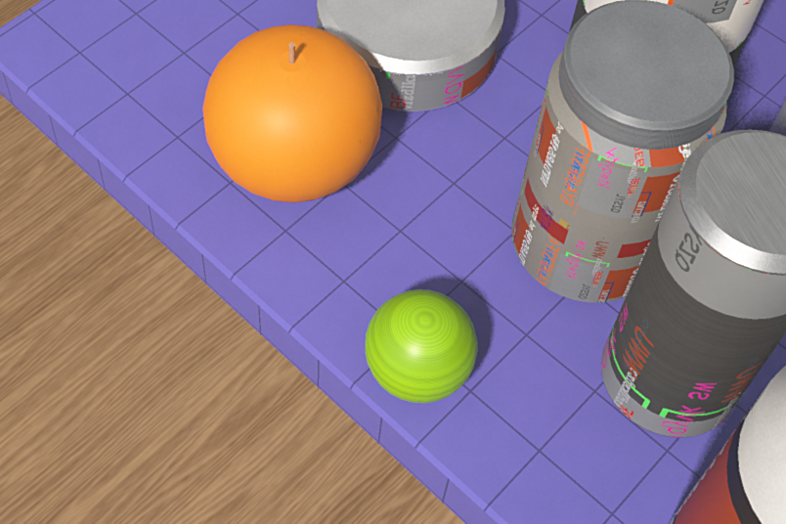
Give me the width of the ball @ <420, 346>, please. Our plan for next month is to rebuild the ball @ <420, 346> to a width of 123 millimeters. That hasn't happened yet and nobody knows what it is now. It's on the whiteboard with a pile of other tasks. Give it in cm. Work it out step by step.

Distance ≈ 46.5 cm
Edges: (365, 346), (476, 346)
Apparent span = 476 - 365 = 111 px
Focal length ≈ 1250 px
Actual span = distance × apparent span / focal length = 46.5 × 111 / 1250 = 4.1 cm
